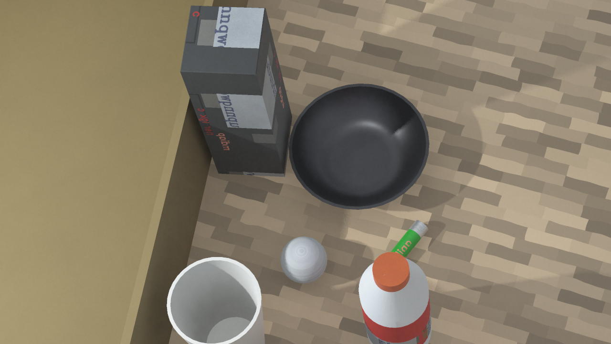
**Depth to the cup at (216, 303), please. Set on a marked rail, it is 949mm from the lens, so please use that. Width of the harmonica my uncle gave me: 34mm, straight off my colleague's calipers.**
949mm.

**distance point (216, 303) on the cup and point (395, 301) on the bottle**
141mm.

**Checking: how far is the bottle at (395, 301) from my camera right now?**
869mm.

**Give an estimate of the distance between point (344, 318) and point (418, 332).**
71mm.

